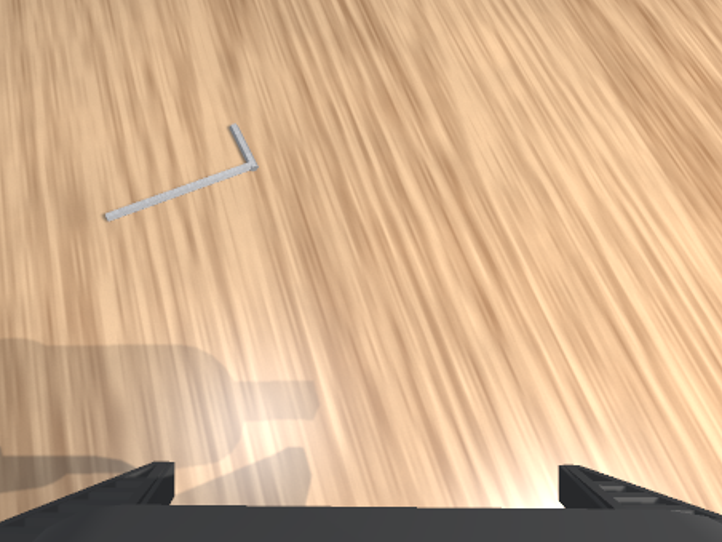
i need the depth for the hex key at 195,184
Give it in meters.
0.273 meters.
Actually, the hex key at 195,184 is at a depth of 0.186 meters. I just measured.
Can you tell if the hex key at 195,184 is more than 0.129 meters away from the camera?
Yes.
